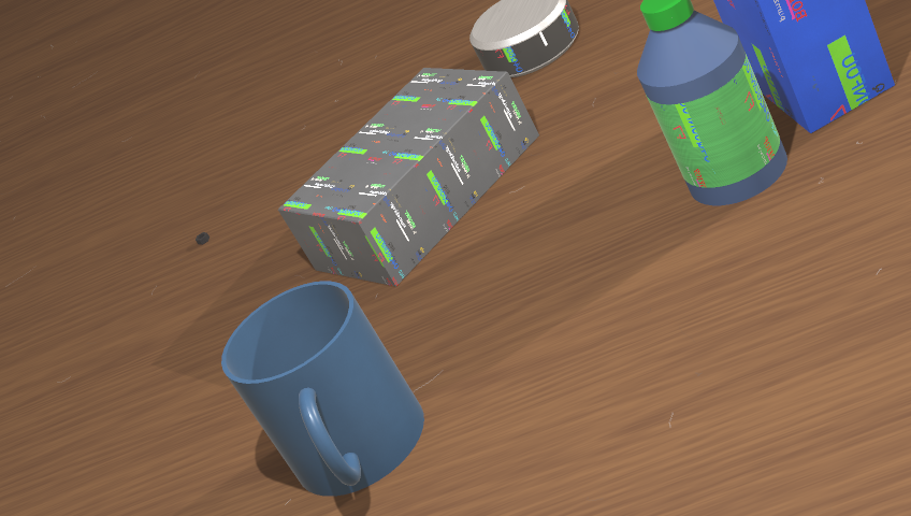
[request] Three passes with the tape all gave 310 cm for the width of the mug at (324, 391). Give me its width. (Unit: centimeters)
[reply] That 310 cm doesn't fit this picture. I'd estimate 8.5 cm.
